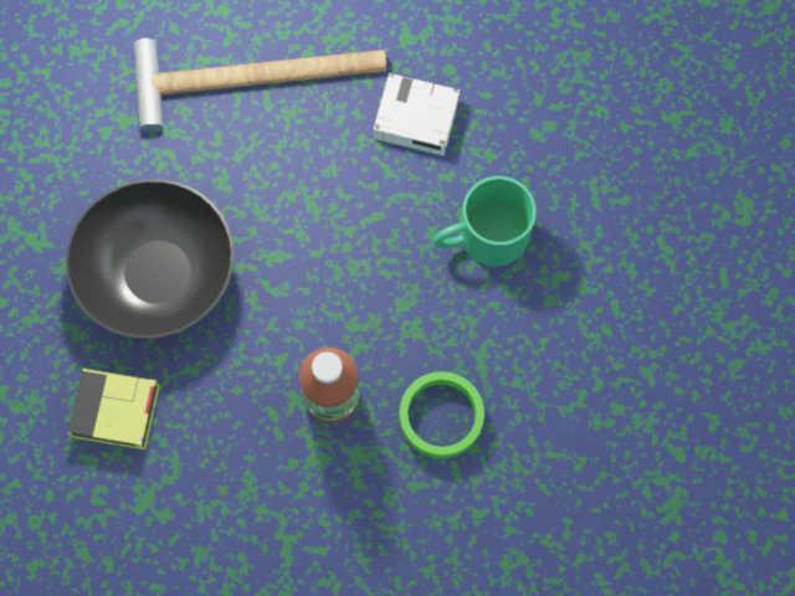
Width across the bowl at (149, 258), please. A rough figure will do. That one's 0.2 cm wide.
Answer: Roughly 0.2 m. The 0.2 cm figure must have the wrong number or unit.
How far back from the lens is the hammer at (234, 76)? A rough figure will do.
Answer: 1.7 m
